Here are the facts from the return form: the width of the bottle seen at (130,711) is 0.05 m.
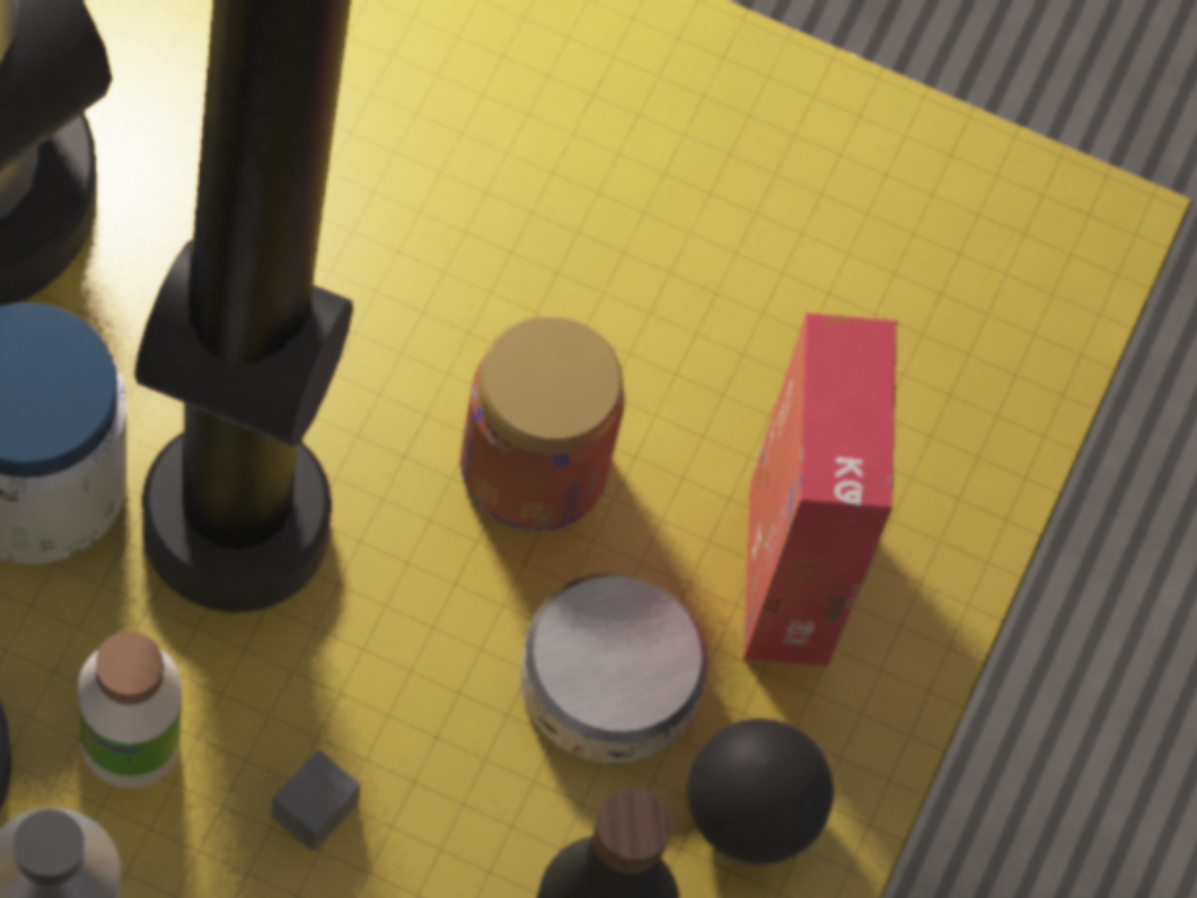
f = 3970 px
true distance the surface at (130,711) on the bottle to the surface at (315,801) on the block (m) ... 0.11
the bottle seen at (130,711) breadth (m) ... 0.05
